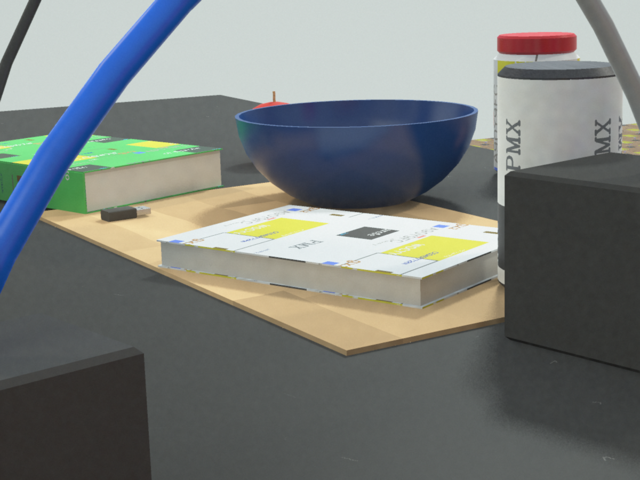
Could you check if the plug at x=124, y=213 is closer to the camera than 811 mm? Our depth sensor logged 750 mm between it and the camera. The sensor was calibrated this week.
yes
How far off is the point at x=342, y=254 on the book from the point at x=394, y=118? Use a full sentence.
The straight-line distance between the point at x=342, y=254 on the book and the point at x=394, y=118 is 283 mm.
